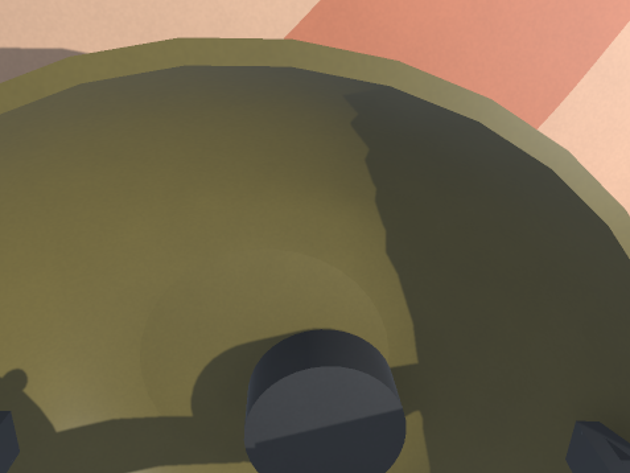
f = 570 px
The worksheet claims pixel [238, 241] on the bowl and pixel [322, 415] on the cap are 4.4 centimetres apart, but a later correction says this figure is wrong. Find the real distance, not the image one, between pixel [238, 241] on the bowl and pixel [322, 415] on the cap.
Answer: About 4.1 centimetres.
